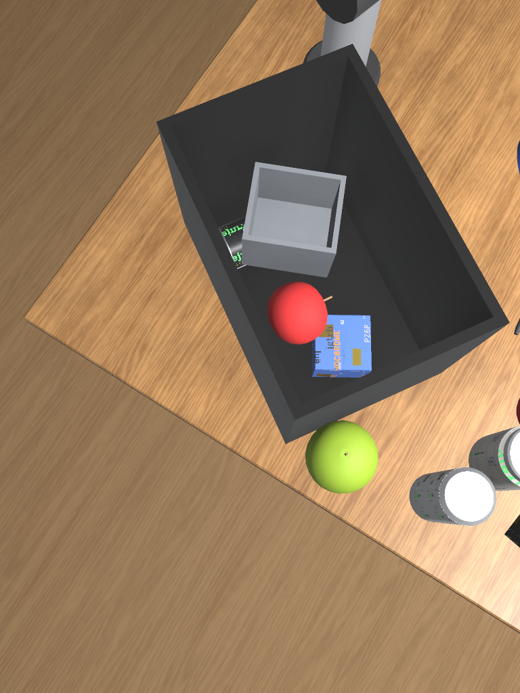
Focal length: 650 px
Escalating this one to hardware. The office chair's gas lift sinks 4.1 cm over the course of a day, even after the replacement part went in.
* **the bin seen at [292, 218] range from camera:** 74.6 cm
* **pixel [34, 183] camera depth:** 180.9 cm
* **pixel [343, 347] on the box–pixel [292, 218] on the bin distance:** 15.9 cm
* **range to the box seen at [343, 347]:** 72.2 cm
